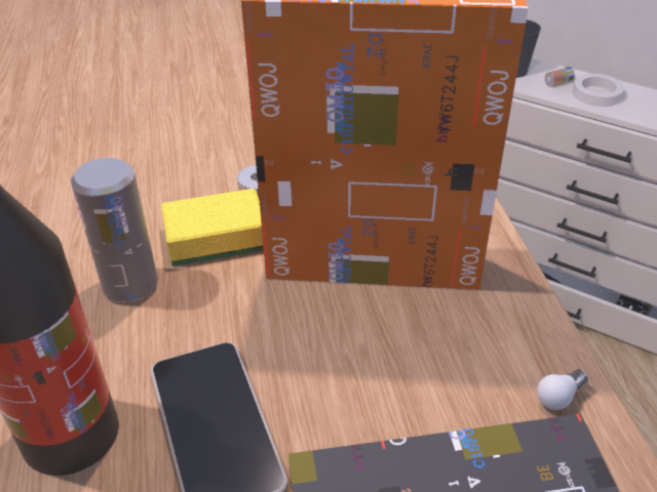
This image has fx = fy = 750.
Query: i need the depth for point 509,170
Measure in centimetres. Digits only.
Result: 183
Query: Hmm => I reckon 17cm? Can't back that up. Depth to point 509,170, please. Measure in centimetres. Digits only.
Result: 183
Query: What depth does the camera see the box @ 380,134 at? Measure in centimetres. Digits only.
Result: 60.6
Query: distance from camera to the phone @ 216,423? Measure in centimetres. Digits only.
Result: 58.9
